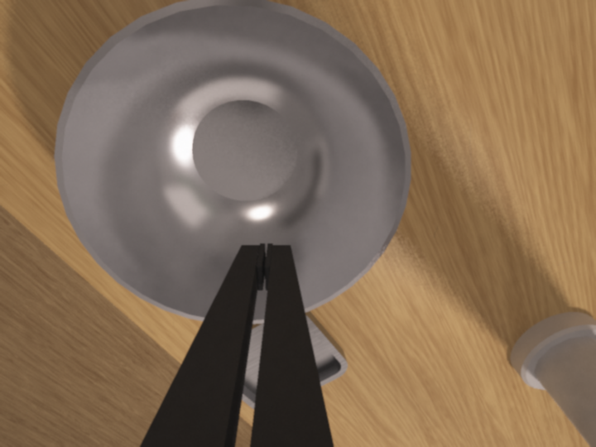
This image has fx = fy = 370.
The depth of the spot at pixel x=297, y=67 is 19.9 centimeters.
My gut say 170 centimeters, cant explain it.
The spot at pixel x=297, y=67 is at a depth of 19.9 centimeters.
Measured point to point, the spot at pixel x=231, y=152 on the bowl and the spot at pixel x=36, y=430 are 192.7 centimeters apart.
